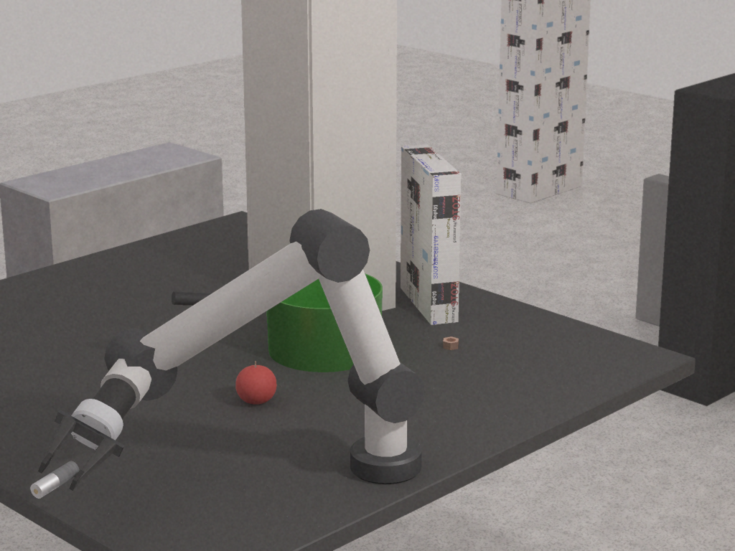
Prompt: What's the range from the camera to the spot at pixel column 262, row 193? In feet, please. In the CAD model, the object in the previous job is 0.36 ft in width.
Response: 9.8 ft

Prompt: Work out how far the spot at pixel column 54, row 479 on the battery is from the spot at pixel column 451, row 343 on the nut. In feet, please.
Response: 2.9 ft

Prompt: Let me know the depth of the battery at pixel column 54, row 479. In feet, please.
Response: 7 ft

